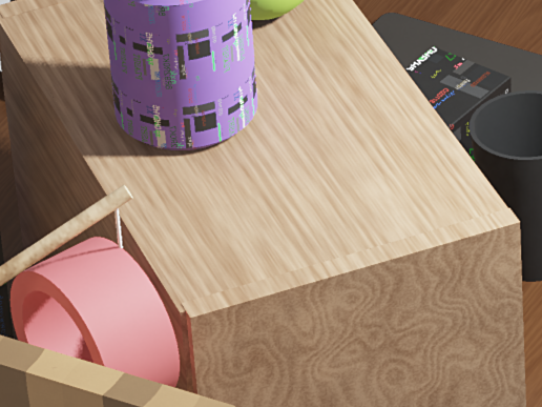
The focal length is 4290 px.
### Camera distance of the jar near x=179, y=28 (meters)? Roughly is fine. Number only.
2.5

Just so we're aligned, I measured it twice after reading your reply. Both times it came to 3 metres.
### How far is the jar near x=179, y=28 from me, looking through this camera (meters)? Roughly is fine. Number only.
3

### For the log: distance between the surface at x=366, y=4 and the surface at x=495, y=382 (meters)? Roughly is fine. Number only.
0.7

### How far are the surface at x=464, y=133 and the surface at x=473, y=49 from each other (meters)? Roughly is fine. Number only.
0.2

